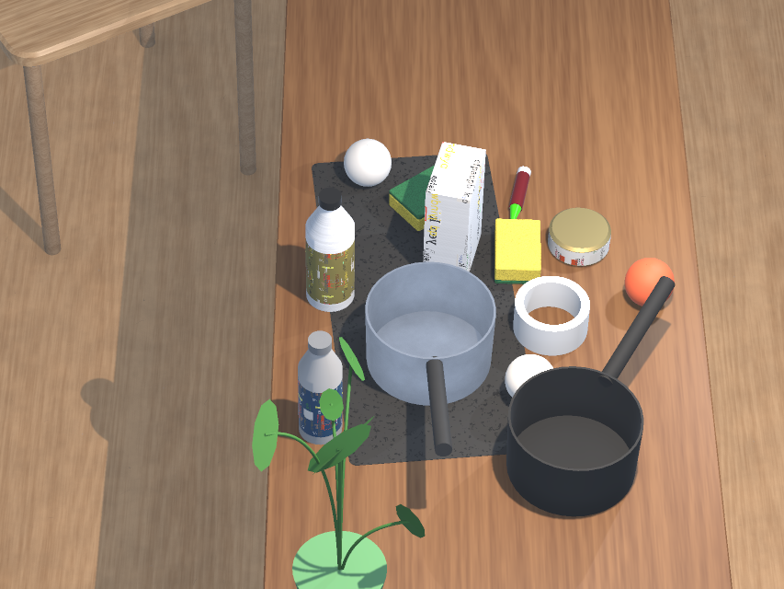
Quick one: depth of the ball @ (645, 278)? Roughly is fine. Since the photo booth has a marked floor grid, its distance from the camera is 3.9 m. 3.9 m
